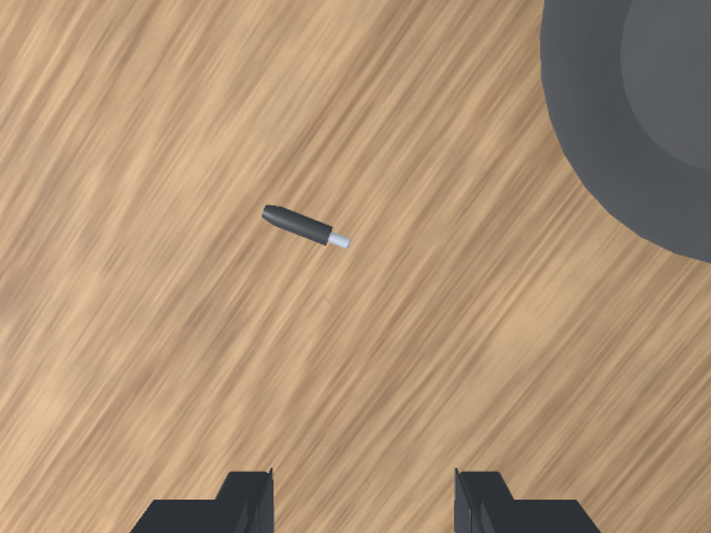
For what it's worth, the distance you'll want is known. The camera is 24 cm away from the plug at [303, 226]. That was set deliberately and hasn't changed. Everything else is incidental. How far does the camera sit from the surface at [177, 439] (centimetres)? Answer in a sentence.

Along the camera's viewing axis, the surface at [177, 439] is 26.6 cm out.

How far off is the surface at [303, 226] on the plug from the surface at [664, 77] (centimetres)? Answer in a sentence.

As the crow flies, the surface at [303, 226] on the plug to the surface at [664, 77] is 18.8 cm.

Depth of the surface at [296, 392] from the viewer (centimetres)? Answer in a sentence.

Relative to the camera, the surface at [296, 392] sits at a depth of 26.2 cm.

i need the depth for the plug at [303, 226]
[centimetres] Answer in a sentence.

The camera is separated from the plug at [303, 226] by 24 cm.

